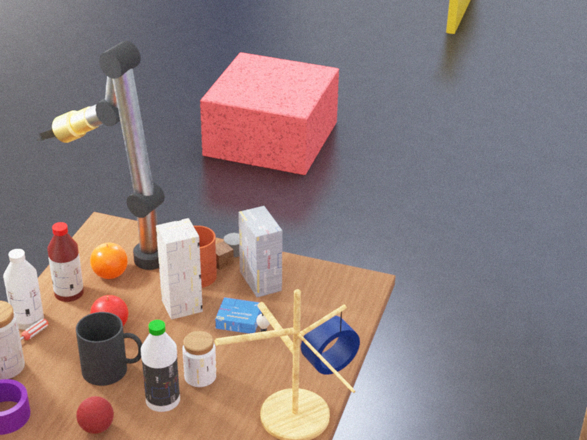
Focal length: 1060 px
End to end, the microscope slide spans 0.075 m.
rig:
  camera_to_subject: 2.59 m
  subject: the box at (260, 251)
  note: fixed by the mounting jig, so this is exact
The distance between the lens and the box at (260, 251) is 2.59 m.
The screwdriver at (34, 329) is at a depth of 2.53 m.
